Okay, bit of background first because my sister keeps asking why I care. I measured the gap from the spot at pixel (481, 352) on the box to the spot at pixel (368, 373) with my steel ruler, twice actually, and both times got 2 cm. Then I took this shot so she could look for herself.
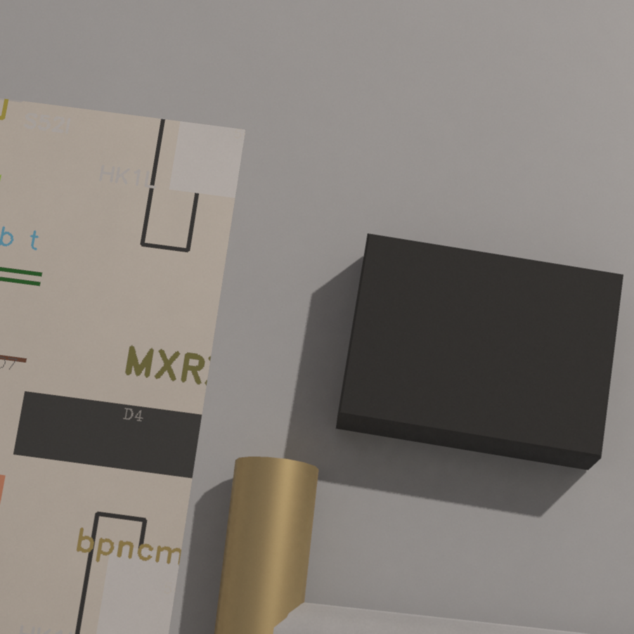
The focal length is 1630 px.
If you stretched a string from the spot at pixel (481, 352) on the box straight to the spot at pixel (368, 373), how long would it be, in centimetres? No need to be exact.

It's 2 cm.

